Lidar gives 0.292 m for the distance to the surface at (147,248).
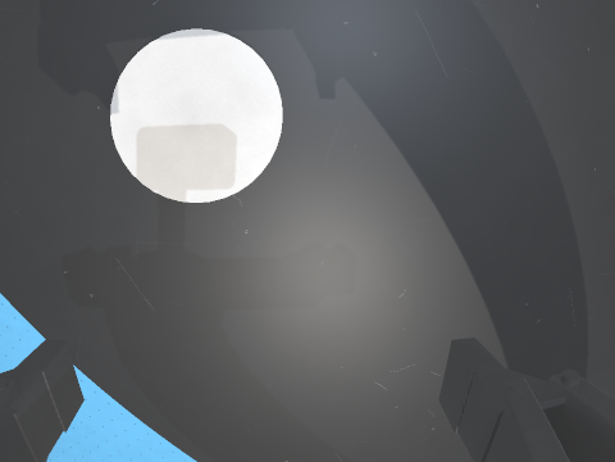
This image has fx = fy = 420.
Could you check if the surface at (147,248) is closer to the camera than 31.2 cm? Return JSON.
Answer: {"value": true}
